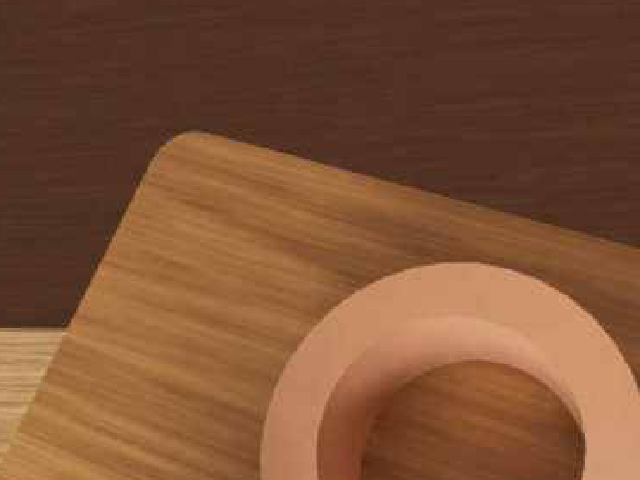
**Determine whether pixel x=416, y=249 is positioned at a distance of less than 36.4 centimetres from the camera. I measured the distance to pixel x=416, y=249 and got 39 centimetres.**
no

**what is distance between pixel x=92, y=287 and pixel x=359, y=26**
around 125.4 centimetres

